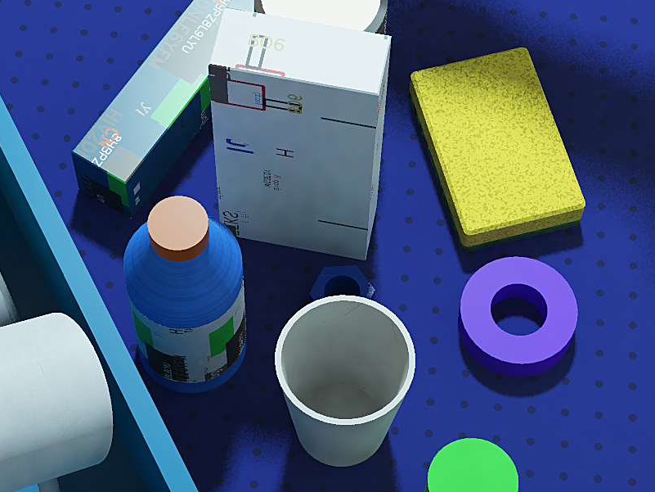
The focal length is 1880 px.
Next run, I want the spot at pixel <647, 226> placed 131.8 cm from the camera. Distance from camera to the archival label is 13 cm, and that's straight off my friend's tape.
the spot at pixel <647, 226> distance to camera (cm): 109.5
